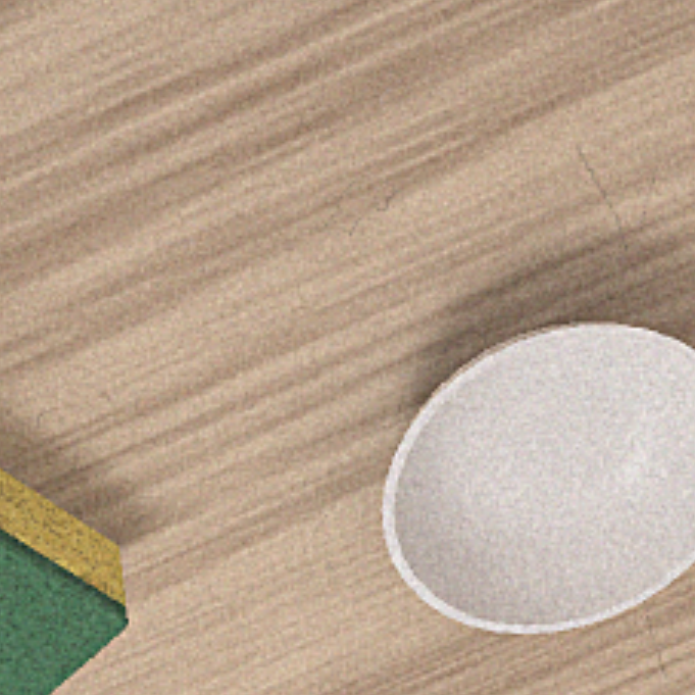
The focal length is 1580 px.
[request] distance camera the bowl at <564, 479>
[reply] roughly 43.1cm
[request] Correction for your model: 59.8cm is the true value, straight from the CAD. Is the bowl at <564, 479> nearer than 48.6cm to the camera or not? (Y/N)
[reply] N
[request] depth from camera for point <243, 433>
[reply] roughly 56.8cm
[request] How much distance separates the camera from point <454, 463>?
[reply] roughly 58.5cm
